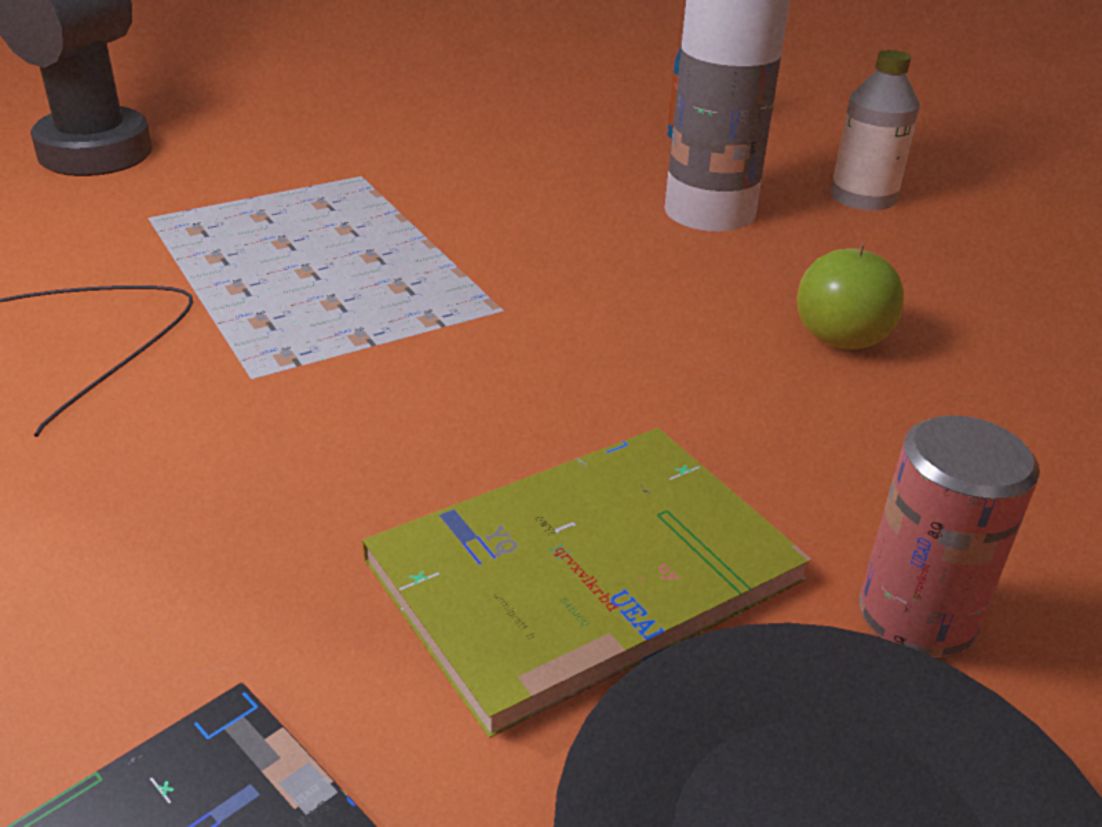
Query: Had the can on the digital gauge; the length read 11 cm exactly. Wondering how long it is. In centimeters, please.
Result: 11 centimeters.
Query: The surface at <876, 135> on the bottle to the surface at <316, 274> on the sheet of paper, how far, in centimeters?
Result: It comes to 45.8 centimeters.
